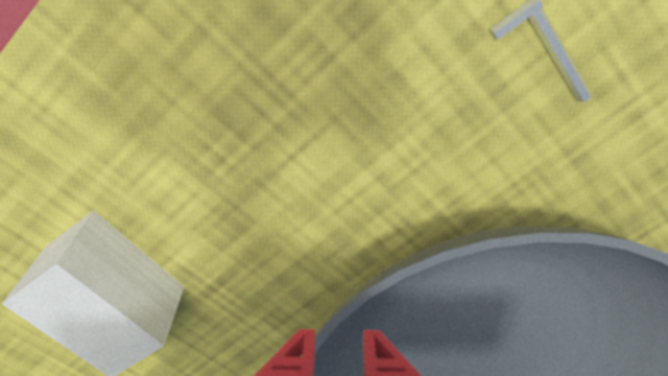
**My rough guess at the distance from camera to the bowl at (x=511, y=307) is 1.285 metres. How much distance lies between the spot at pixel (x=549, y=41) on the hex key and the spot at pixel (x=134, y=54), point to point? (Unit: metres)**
0.114 metres or so.

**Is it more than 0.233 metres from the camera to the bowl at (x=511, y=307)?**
No

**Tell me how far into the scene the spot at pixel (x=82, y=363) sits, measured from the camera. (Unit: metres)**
0.203 metres or so.

